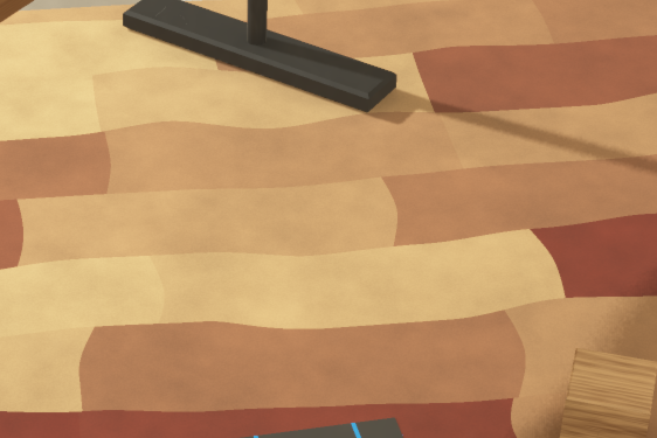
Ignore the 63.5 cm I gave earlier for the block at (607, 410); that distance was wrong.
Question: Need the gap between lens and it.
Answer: 81.4 cm.

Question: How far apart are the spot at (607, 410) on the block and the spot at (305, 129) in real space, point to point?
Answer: 28.2 cm.

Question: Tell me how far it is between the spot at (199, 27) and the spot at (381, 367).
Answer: 28.8 cm.

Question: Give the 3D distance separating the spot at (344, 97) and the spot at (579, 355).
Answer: 26.1 cm.

